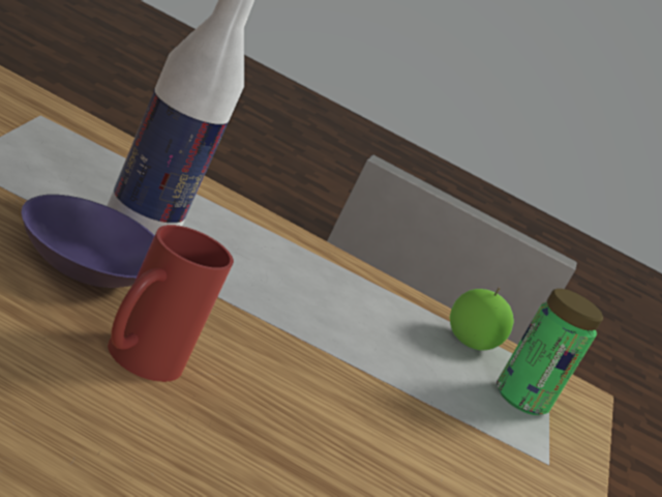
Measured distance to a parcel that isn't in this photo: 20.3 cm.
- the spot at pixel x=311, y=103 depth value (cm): 563
